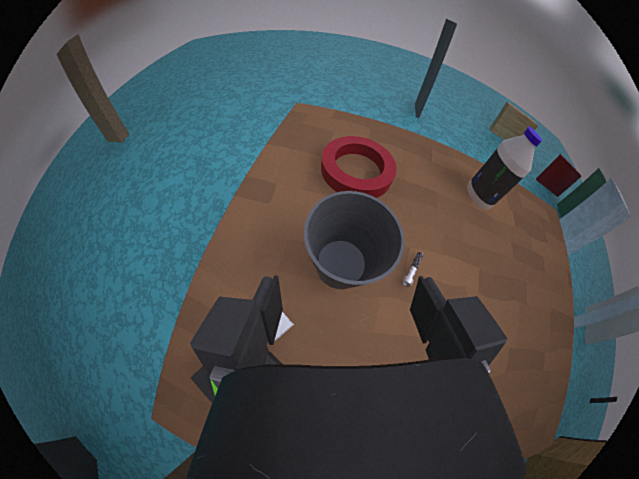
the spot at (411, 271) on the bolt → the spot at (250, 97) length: 1.978 m
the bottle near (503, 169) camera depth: 0.241 m
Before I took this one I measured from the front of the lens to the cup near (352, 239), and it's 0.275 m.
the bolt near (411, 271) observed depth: 0.262 m
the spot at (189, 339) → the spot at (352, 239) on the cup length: 0.247 m
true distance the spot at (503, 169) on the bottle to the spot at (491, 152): 2.092 m
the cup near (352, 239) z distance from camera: 0.275 m
